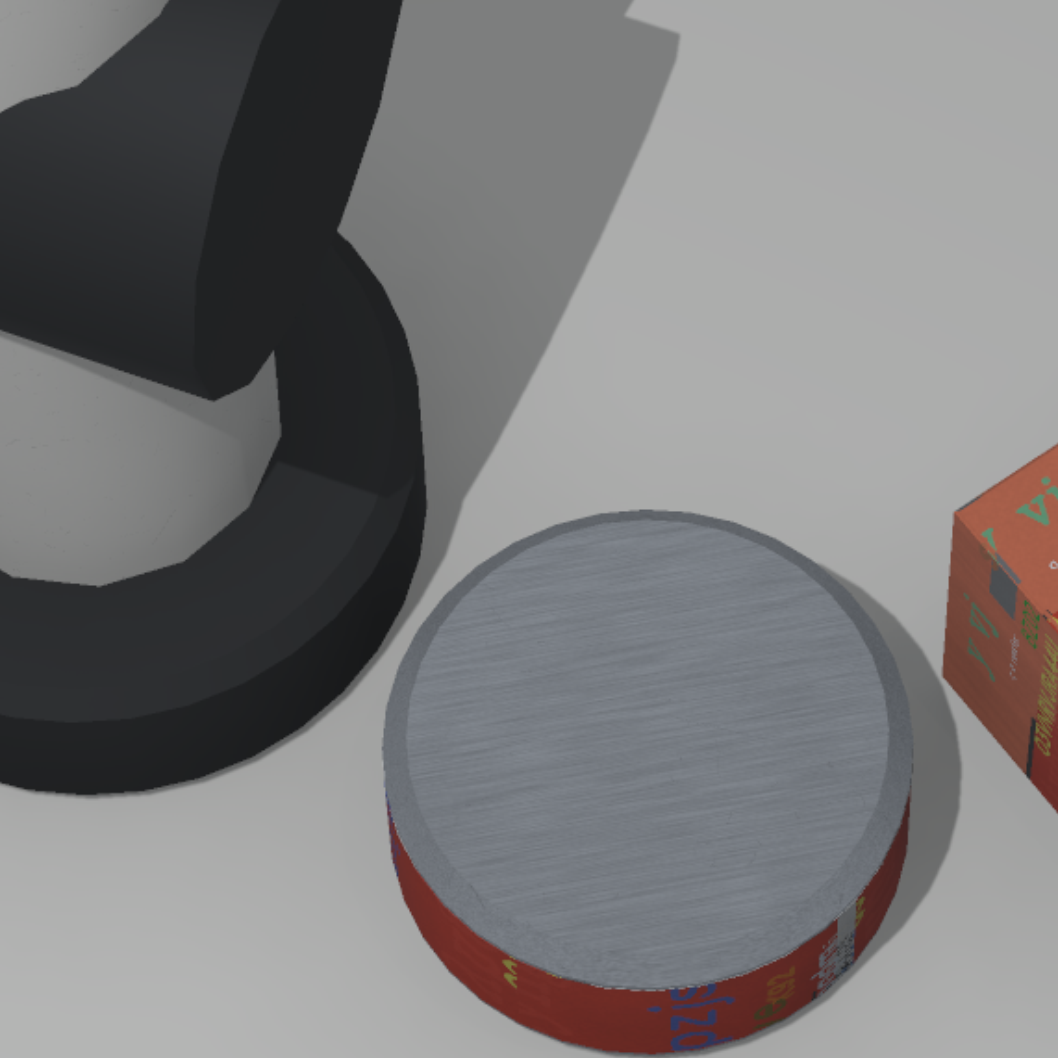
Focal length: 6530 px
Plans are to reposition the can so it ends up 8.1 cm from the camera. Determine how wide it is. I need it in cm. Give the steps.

Depth ≈ 103.8 cm
Edge pixels: (386, 782), (910, 782)
Size in pixels = 910 - 386 = 524 px
Real size = depth * size in pixels / focal length = 103.8 * 524 / 6530 = 8.3 cm
